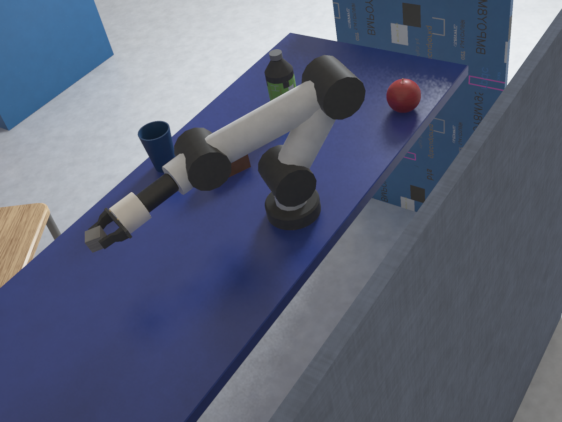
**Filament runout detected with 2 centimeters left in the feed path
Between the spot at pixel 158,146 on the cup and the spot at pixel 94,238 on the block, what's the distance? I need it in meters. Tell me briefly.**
About 0.35 meters apart.

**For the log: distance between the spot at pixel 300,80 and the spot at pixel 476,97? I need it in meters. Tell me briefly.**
~0.6 meters

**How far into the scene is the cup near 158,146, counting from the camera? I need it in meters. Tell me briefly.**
Estimated at 1.49 meters.

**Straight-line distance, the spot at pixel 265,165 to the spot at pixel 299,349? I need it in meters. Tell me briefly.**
It's about 0.99 meters.

